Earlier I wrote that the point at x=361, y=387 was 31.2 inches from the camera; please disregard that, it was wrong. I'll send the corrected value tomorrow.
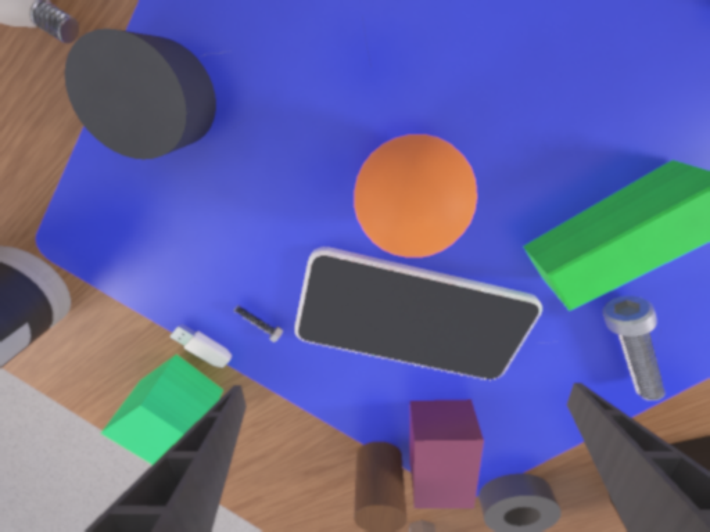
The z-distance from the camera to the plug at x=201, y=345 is 9.7 inches.
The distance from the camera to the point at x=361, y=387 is 10.7 inches.
